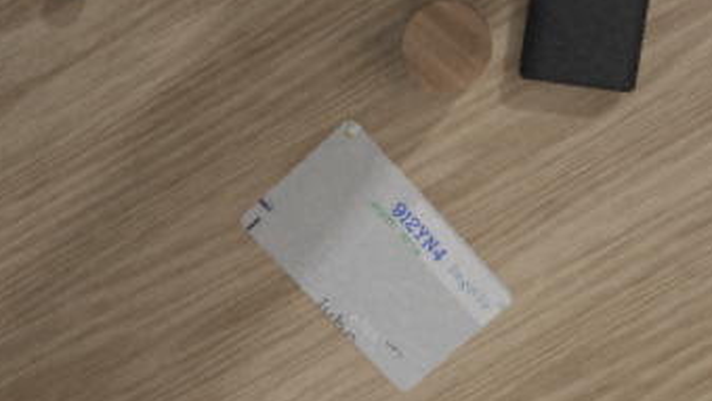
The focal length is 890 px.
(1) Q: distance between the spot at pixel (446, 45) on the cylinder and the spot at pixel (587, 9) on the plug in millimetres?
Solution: 50 millimetres.
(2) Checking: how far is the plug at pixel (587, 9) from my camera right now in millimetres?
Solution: 282 millimetres.
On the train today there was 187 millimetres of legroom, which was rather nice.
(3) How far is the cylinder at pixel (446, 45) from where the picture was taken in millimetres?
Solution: 270 millimetres.
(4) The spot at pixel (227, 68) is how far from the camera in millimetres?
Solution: 311 millimetres.
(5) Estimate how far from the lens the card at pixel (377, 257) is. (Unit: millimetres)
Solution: 313 millimetres.
